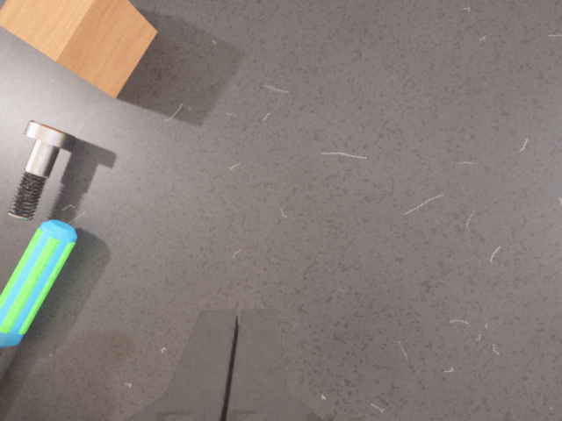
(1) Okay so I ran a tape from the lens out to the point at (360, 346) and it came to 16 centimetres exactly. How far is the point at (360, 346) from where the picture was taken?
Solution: 16 centimetres.
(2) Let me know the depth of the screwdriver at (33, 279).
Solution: 17.9 centimetres.
